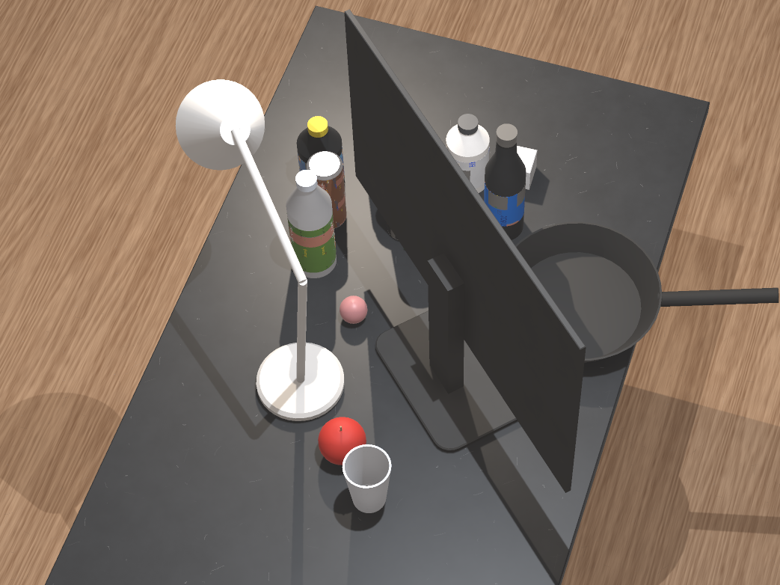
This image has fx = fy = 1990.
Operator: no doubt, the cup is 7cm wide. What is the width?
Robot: It's 7cm, as stated.
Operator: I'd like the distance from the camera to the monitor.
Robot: 308cm.
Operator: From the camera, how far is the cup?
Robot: That's 323cm.
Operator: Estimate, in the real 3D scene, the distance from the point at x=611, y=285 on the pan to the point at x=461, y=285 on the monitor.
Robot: It comes to 47cm.
